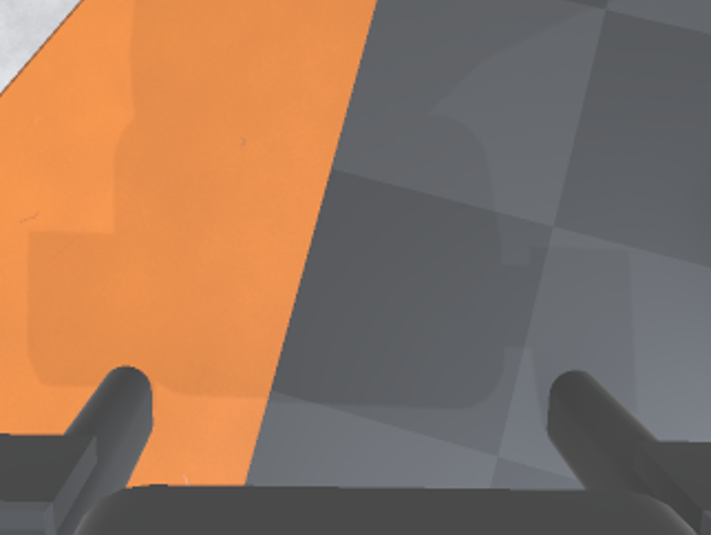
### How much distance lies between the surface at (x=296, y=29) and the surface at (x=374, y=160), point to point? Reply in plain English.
It comes to 0.04m.

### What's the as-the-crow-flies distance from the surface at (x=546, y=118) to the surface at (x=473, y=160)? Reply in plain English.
Approximately 0.021m.

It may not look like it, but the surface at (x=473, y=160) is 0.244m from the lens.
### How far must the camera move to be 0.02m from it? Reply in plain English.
It works out to 0.224m.

